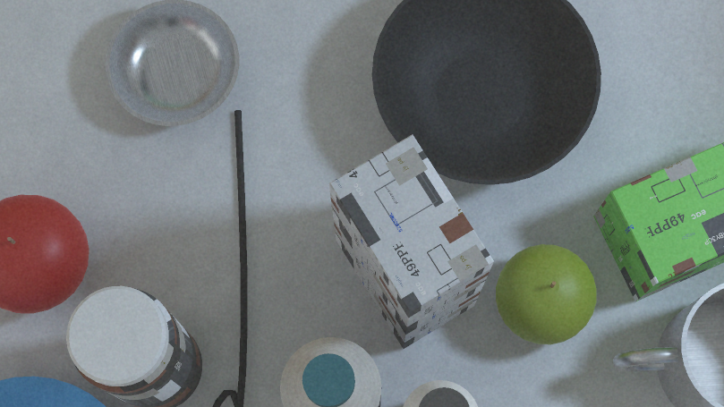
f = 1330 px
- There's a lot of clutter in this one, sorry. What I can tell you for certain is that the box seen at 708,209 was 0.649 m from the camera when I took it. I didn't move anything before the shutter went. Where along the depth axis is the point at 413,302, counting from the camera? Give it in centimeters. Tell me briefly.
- The camera sees the point at 413,302 at a depth of 57.3 cm.
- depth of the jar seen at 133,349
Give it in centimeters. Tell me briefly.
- The camera sees the jar seen at 133,349 at a depth of 57.1 cm.
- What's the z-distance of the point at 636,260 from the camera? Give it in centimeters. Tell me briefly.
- The point at 636,260 is at a depth of 65.8 cm.
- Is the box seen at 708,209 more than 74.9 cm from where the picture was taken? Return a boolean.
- false
